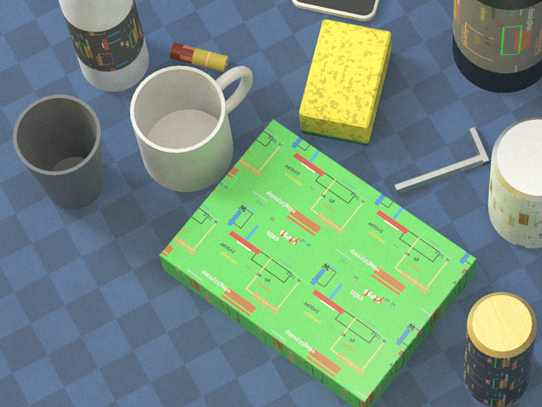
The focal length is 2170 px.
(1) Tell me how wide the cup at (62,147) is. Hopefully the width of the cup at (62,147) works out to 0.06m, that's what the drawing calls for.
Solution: Approx. 0.07m
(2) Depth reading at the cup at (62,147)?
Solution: Approx. 1.84m
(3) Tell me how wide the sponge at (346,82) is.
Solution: Approx. 0.06m
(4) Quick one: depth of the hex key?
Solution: Approx. 1.84m
